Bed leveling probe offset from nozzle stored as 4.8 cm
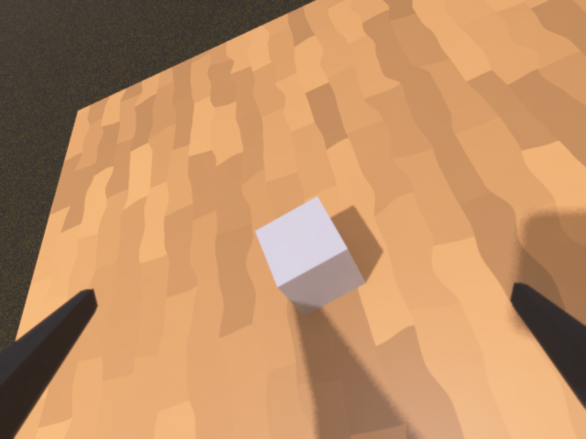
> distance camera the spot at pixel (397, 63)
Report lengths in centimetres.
22.7 cm
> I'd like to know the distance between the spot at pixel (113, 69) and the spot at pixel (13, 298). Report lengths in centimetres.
130.5 cm
